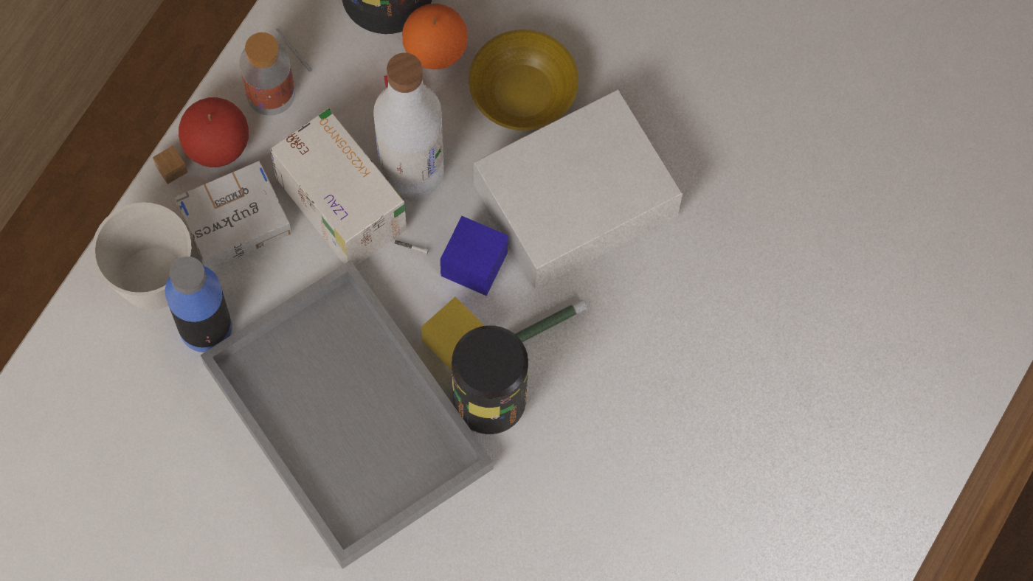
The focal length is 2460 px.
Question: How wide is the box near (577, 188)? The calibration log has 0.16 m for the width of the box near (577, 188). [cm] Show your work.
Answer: True size ≈ 16.0 cm (as stated)
Answer: 16.0 cm
